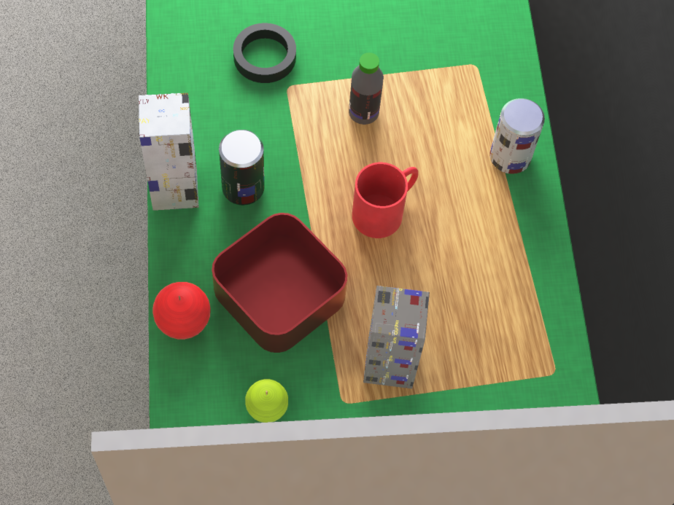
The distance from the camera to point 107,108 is 9.9 ft.
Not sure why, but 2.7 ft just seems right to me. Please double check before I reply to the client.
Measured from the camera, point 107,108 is 9.9 ft away.
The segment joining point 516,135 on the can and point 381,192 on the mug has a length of 0.7 ft.
